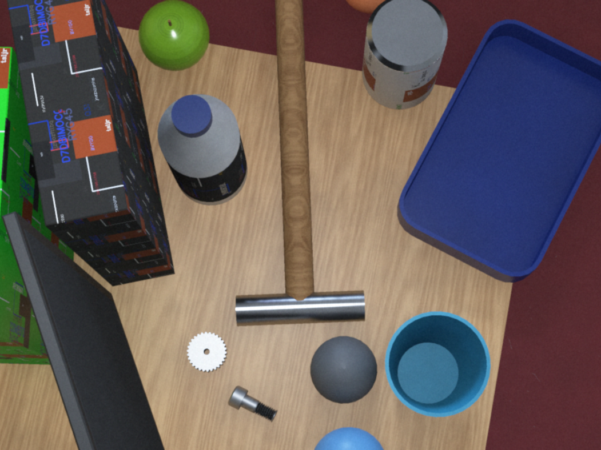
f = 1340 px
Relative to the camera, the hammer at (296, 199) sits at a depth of 116 cm.
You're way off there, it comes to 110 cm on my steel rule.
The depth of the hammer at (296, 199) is 110 cm.
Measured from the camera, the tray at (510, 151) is 113 cm away.
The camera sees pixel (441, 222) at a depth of 112 cm.
